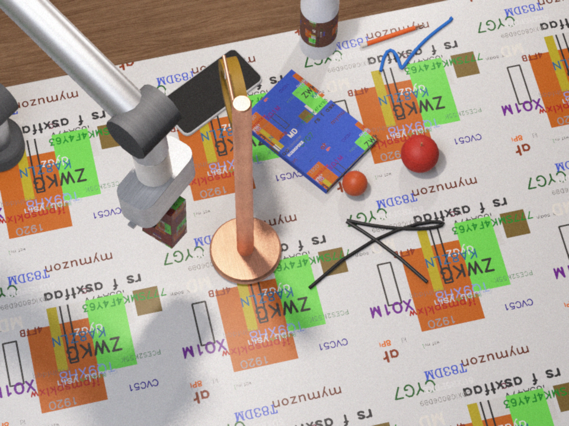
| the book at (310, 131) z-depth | 2.93 metres |
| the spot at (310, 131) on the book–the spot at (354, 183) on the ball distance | 0.12 metres |
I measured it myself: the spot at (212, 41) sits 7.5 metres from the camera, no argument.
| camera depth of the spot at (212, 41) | 7.5 metres |
